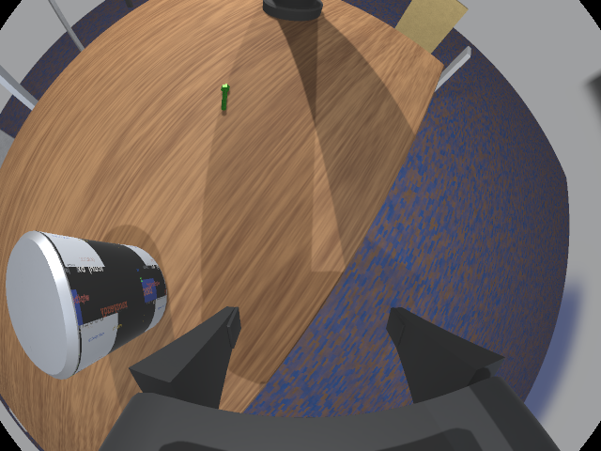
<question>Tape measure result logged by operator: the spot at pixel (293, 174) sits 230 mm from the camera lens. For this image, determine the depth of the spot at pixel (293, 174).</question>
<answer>230 mm</answer>
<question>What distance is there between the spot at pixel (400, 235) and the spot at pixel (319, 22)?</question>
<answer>about 1496 mm</answer>
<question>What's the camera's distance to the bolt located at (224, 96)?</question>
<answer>about 224 mm</answer>
